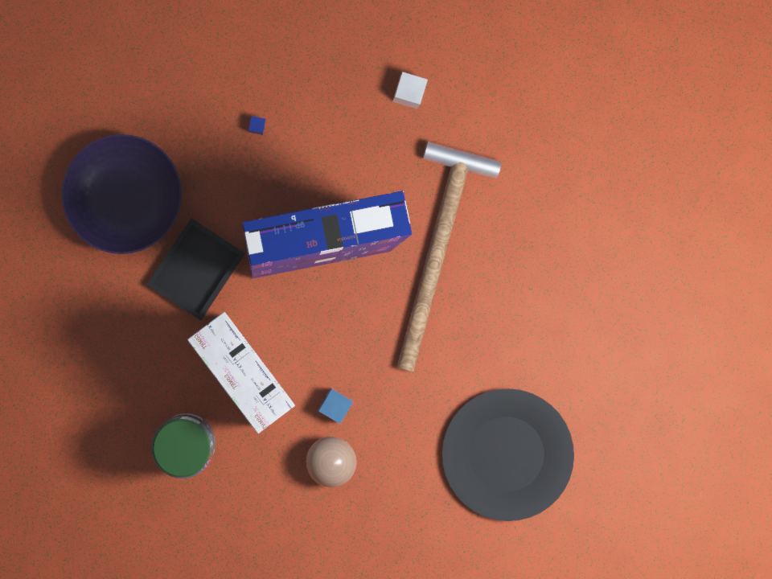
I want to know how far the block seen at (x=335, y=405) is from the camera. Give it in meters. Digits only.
2
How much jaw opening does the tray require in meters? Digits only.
0.09
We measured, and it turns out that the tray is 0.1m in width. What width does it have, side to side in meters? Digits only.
0.1
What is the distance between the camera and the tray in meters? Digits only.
2.21
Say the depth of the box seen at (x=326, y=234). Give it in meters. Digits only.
1.9
